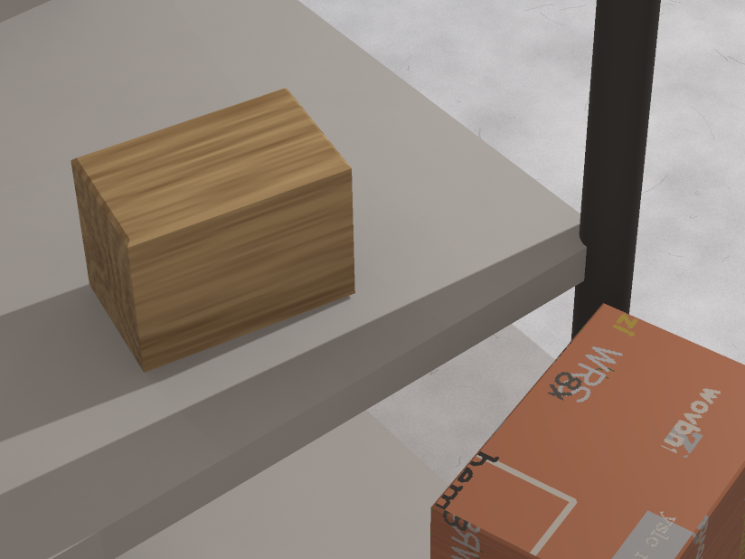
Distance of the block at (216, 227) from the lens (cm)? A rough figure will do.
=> approximately 55 cm
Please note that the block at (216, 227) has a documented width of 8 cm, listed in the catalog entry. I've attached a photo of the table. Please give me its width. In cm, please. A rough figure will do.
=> 8 cm
